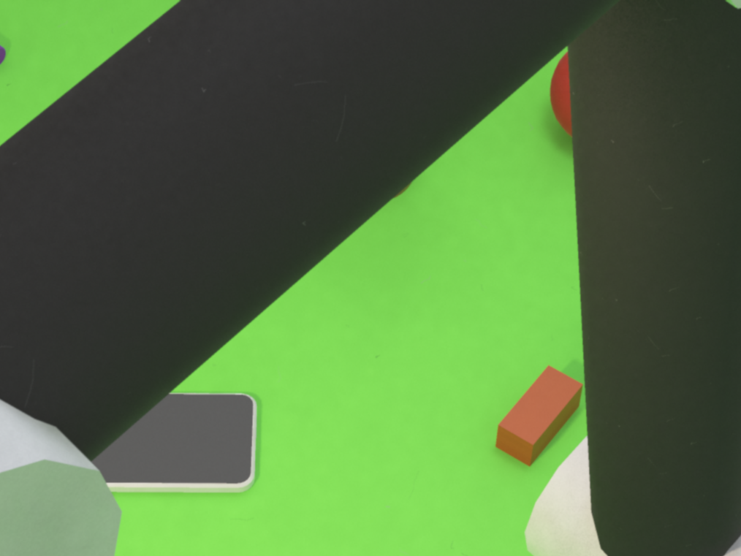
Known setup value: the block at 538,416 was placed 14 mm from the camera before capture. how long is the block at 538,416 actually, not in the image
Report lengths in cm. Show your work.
14 mm can't be right, so I'll go by the picture.
Distance from the camera: about 119.1 cm
Endpoints: (507, 453), (570, 377)
Size in the image = sqrt((570 - 507)^2 + (453 - 377)^2) = 99 px
Focal length: about 1950 px
Actual size = distance from the camera * size in the image / focal length = 119.1 * 99 / 1950 = 6.0 cm
